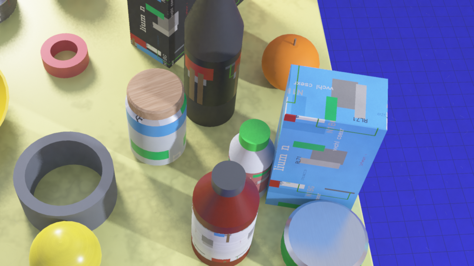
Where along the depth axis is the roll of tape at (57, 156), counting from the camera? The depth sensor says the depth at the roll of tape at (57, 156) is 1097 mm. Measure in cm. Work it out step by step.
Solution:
Depth ~ 109.7 cm (given)
So the depth is 109.7 cm.
